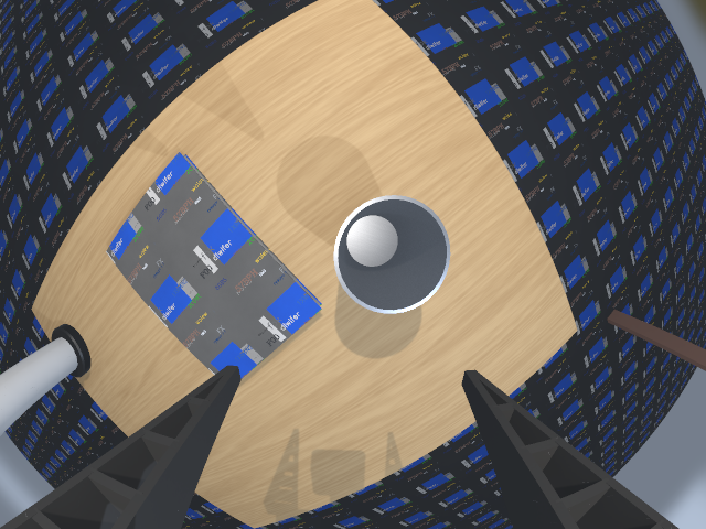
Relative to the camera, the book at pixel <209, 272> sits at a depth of 29.2 cm.
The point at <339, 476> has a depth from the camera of 38.4 cm.
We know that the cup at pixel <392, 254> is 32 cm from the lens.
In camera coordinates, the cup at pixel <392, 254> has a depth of 32 cm.
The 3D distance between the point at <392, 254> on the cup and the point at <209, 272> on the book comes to 20.4 cm.
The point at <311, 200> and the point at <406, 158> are 11.5 cm apart.
